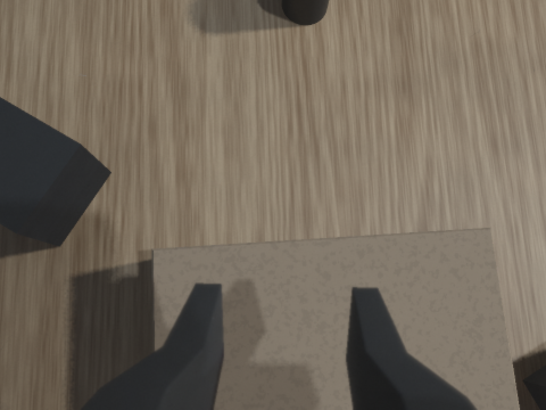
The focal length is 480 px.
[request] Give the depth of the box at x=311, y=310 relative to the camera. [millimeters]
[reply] 174 mm
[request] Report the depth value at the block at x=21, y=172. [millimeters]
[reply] 171 mm
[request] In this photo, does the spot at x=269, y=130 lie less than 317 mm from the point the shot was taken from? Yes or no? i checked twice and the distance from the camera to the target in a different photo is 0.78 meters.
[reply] yes
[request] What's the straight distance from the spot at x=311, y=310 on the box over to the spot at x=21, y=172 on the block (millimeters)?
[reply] 112 mm
